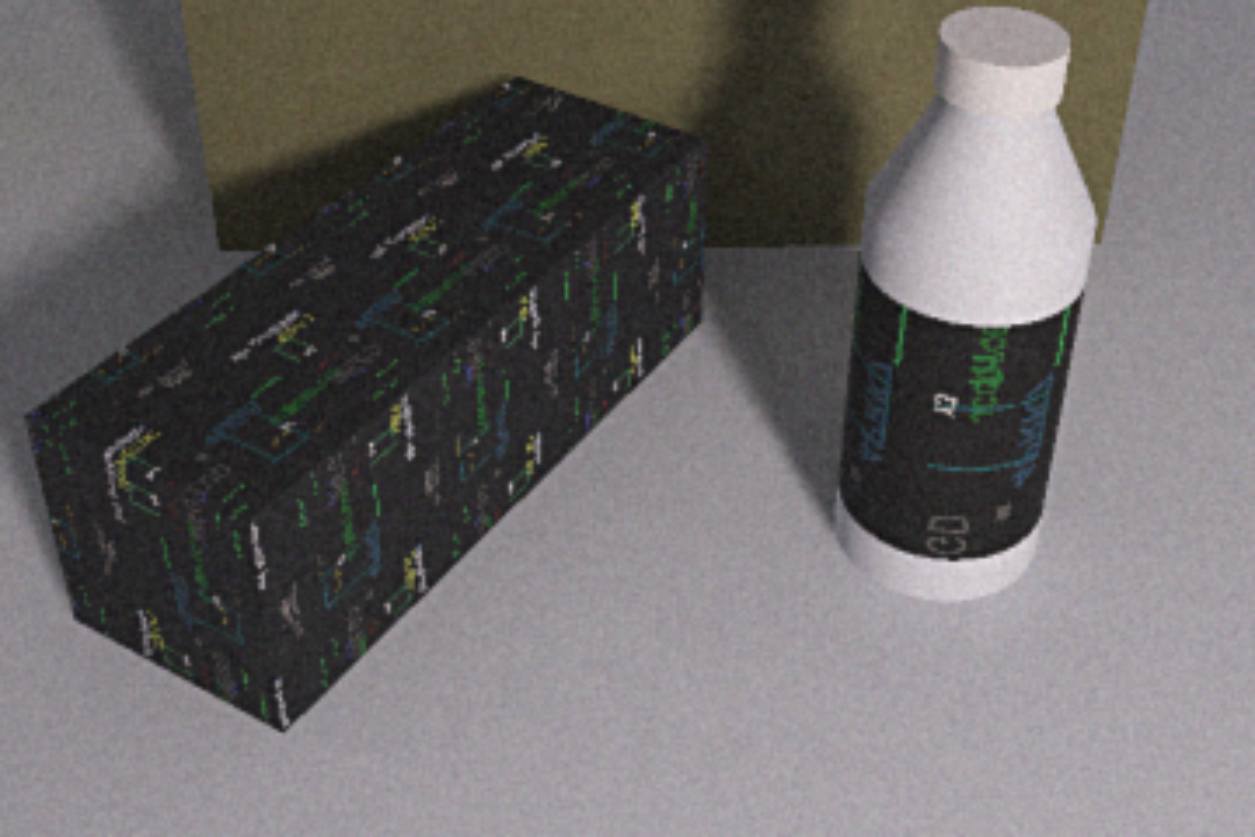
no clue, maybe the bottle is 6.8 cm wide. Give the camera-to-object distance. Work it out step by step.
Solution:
Actual size: about 5.3 cm
Edges: (859, 291), (1077, 314)
Apparent size = sqrt((1077 - 859)^2 + (314 - 291)^2) = 219 px
Focal length: about 1780 px
Depth = focal length * actual size / apparent size = 1780 * 5.3 / 219 = 43.1 cm
